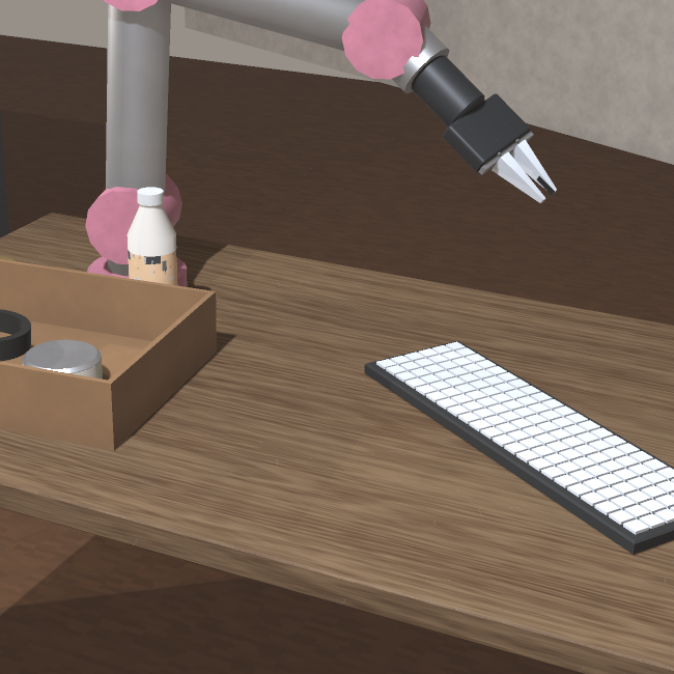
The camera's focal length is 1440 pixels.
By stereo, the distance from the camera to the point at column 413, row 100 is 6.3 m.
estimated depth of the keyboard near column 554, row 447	1.52 m.
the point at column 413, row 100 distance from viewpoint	6.3 m.
